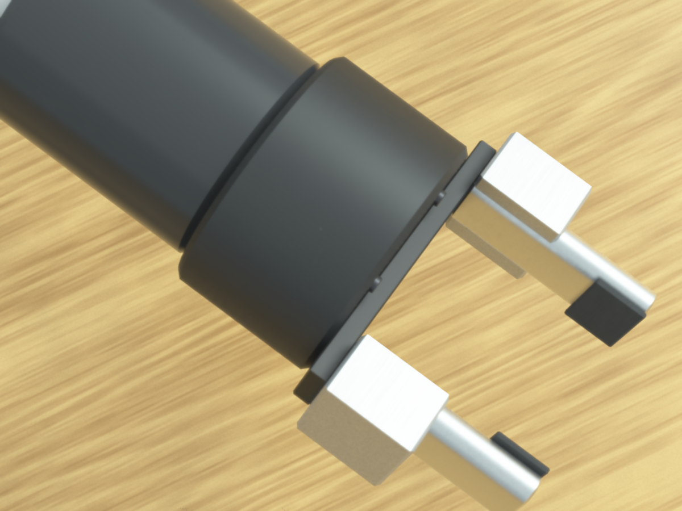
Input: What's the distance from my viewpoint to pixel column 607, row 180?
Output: approximately 683mm
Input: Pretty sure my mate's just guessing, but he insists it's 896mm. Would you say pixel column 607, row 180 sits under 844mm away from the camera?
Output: yes
